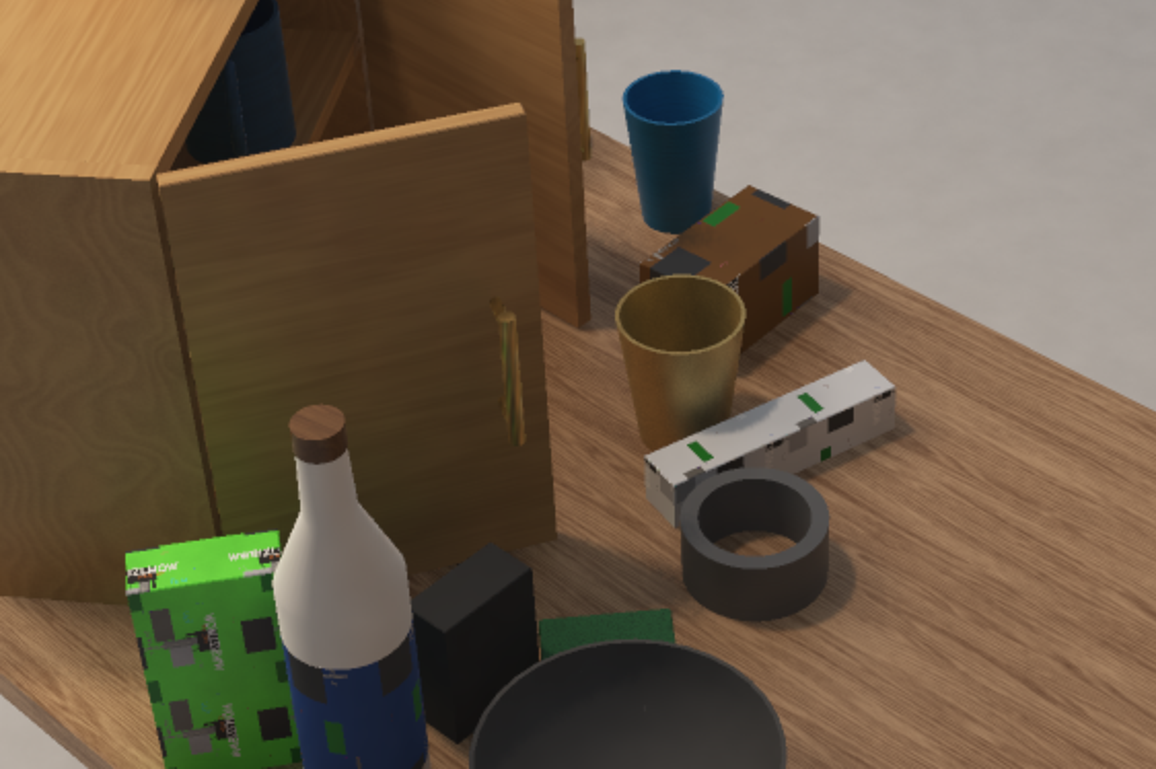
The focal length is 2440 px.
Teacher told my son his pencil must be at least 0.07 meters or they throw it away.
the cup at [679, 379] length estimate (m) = 0.11
